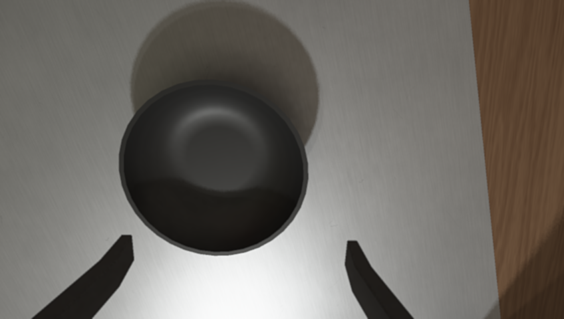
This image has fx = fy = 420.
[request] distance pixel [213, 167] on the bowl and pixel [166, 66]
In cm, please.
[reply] Approximately 7.2 cm.
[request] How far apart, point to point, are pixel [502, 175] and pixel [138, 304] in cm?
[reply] It's about 28.7 cm.
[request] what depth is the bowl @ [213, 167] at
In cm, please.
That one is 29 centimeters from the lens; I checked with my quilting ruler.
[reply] Depth: 29 cm.
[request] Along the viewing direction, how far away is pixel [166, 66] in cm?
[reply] The camera is 27.1 cm from pixel [166, 66].
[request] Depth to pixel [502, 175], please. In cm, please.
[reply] It's 29.4 cm away.
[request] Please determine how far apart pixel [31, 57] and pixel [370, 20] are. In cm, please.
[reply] It comes to 21.7 cm.
